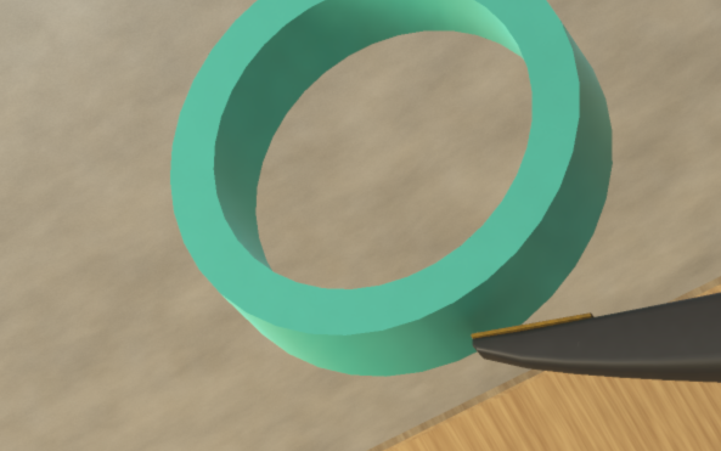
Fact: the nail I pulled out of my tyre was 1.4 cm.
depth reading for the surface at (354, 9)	69.8 cm
